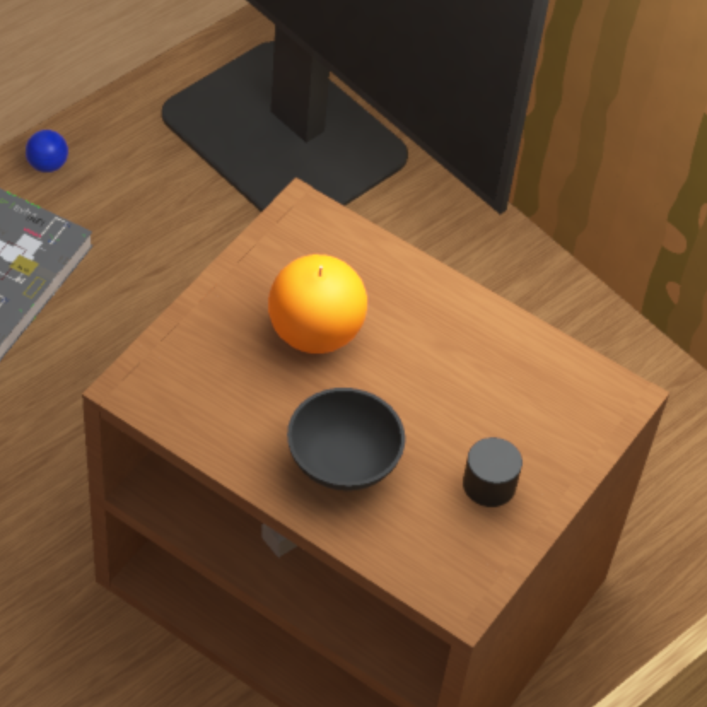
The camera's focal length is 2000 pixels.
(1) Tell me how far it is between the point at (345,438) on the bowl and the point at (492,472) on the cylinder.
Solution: around 0.12 meters
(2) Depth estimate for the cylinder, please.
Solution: around 1.43 meters
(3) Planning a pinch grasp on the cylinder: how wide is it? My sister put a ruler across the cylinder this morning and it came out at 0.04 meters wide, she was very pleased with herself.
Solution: 0.04 meters
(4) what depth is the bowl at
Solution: around 1.57 meters
